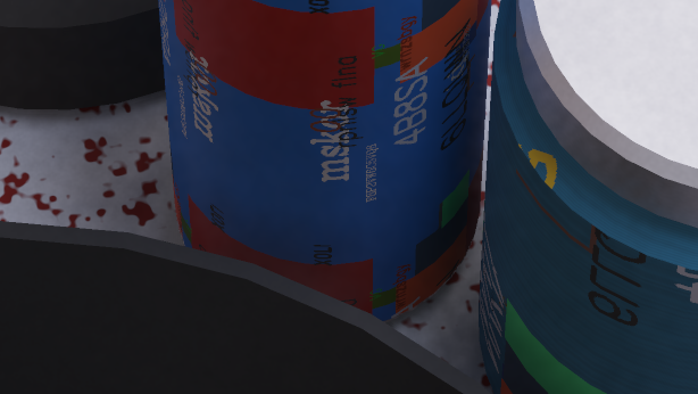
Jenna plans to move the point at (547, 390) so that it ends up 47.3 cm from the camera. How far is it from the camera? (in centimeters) That's 63 cm.
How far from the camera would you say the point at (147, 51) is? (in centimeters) It's 67.8 cm away.
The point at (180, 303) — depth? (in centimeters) Somewhere near 63 cm.
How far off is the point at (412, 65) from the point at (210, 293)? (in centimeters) They're about 5.6 cm apart.
